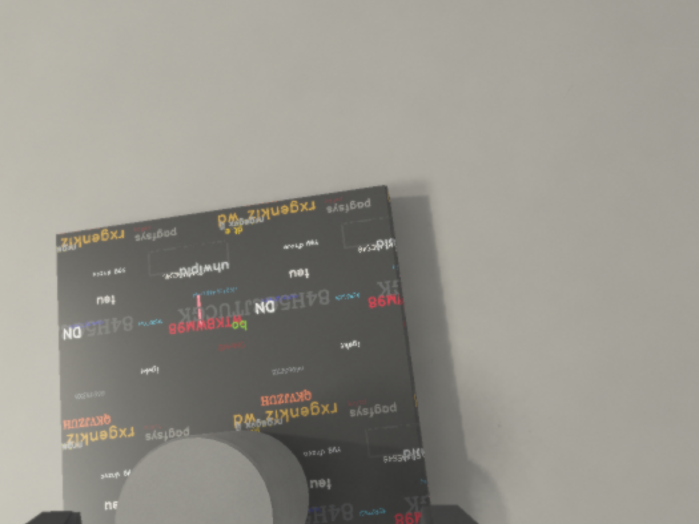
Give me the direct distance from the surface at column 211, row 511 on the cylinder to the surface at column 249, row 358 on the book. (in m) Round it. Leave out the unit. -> 0.08
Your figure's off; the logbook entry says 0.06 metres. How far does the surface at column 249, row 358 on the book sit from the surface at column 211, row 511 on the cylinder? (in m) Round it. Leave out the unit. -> 0.06
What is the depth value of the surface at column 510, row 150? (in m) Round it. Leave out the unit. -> 0.24
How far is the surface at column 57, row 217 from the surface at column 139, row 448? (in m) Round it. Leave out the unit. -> 0.09
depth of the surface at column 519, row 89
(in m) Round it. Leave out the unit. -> 0.24
